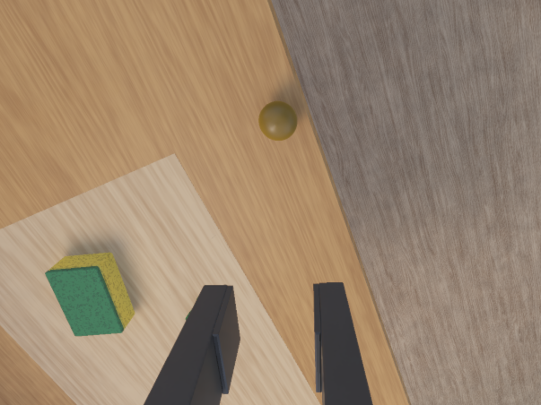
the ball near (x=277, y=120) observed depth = 13.8 in
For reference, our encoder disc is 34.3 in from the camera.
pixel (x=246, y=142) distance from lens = 15.8 in
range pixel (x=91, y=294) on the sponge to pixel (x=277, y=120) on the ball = 12.3 in
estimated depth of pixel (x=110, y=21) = 14.6 in
